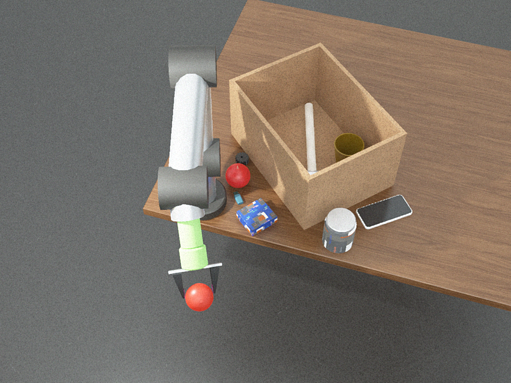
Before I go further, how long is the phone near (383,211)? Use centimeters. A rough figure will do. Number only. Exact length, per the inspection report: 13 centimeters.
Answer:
13
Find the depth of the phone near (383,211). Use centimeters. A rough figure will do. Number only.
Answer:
175
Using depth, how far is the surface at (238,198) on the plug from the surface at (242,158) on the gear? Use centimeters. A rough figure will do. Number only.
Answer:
12
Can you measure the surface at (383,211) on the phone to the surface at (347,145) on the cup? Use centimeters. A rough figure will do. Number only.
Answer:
21
